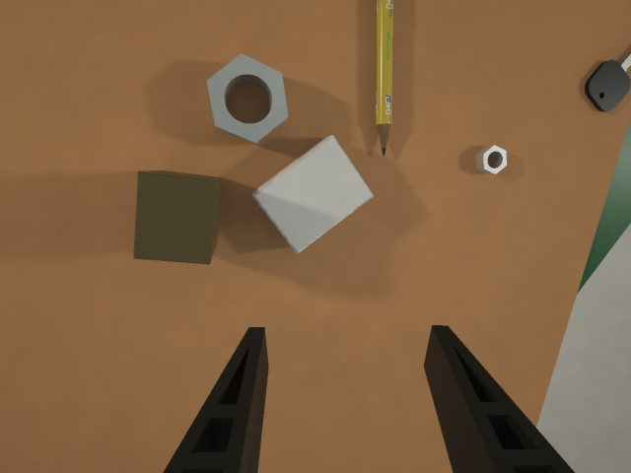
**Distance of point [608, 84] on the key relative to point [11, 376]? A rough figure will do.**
41 centimeters or so.

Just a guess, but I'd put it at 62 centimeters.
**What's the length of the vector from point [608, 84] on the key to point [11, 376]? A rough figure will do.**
I'd say 41 centimeters.

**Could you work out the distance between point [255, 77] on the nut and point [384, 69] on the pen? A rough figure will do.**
Straight line: 7 centimeters.

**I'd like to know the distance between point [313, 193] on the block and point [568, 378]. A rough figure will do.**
roughly 158 centimeters

